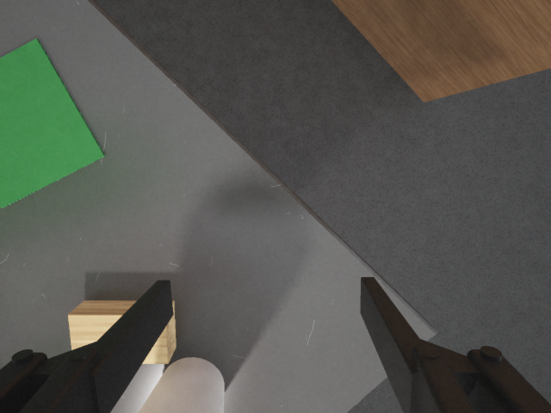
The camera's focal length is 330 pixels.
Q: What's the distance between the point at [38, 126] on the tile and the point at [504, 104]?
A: 0.971 m.
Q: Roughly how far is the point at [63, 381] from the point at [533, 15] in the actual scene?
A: 0.571 m.
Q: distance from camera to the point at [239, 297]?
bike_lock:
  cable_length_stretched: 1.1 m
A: 0.252 m.
